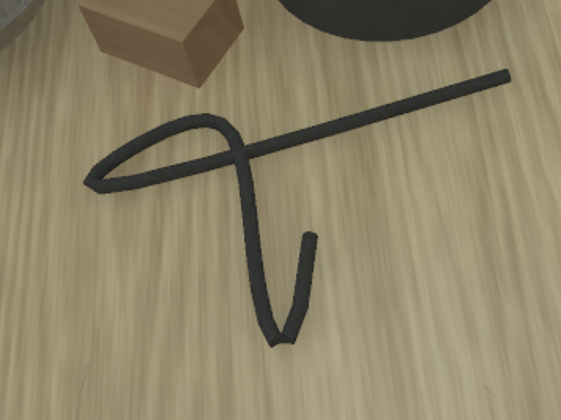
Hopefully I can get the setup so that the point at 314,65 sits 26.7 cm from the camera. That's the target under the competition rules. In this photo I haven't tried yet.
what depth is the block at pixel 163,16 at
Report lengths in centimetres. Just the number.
33.5
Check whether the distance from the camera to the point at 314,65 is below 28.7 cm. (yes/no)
no
